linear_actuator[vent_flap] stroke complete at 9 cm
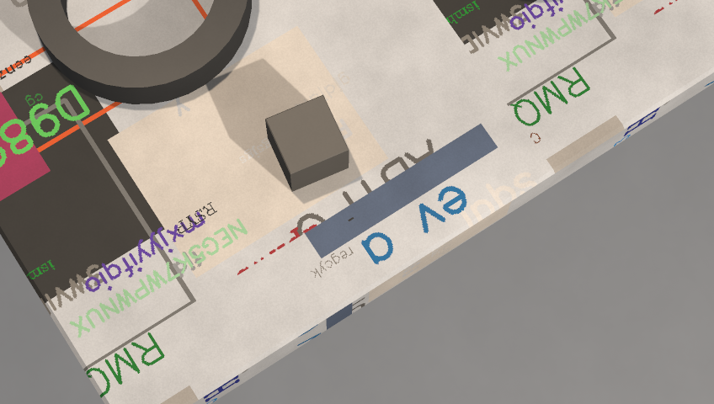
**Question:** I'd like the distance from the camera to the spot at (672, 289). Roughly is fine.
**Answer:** 170 cm

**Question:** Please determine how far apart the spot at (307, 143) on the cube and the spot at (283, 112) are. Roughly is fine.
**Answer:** 2 cm

